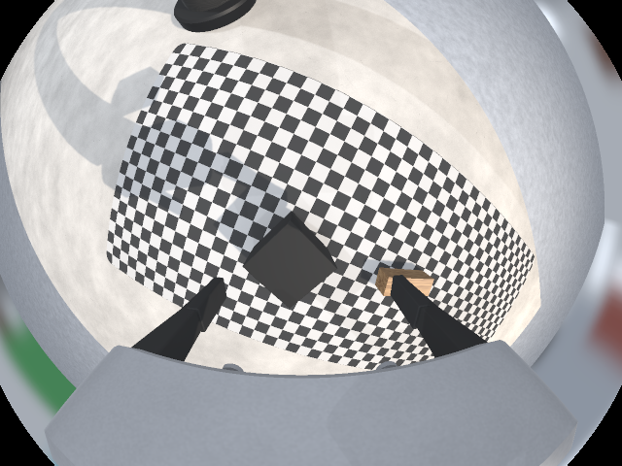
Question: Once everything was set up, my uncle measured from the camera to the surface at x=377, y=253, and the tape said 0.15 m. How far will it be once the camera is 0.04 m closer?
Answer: That comes to 0.11 m.

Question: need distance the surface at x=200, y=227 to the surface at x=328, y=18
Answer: I get 0.184 m.

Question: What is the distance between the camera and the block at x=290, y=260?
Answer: The depth is 0.109 m.

